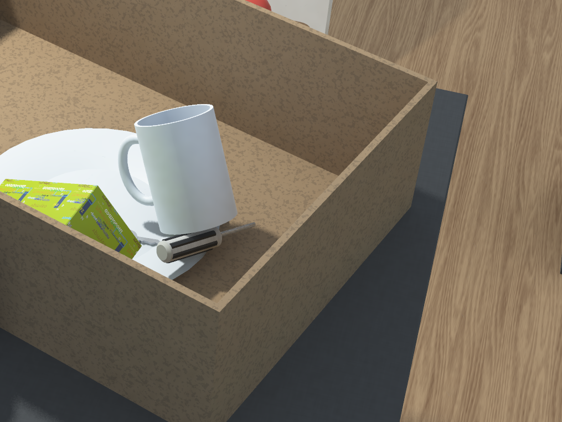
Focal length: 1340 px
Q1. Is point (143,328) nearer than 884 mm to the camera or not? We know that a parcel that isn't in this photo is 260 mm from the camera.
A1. nope

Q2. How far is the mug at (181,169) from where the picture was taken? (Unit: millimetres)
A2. 1306 mm

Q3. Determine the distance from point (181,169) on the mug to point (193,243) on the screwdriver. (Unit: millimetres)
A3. 75 mm

